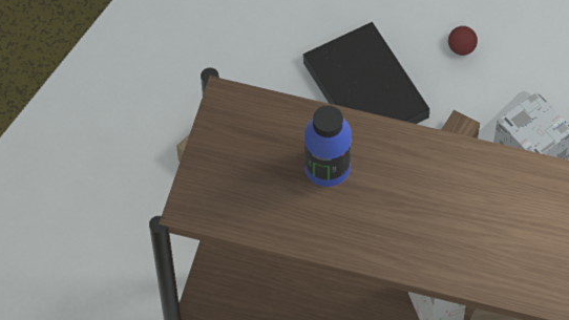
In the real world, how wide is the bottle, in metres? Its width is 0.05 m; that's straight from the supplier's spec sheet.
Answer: 0.05 m
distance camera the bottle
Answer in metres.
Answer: 2.33 m
